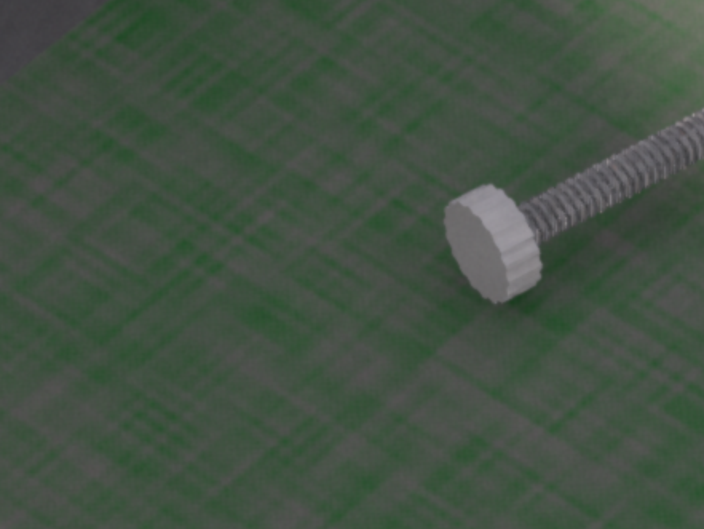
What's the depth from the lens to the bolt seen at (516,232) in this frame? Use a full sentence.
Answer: Along the camera's viewing axis, the bolt seen at (516,232) is 27.1 inches out.
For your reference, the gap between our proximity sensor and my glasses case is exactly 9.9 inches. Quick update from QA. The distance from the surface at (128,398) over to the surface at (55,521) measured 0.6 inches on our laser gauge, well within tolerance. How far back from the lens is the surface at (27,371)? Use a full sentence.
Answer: Relative to the camera, the surface at (27,371) sits at a depth of 27.9 inches.
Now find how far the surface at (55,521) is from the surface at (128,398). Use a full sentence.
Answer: The straight-line distance between the surface at (128,398) and the surface at (55,521) is 0.6 inches.
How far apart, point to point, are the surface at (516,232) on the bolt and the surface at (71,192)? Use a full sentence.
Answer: Measured in 3D, the distance from the surface at (516,232) on the bolt to the surface at (71,192) is 1.7 inches.
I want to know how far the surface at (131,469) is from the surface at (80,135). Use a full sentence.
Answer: The Euclidean distance from the surface at (131,469) to the surface at (80,135) measures 1.6 inches.
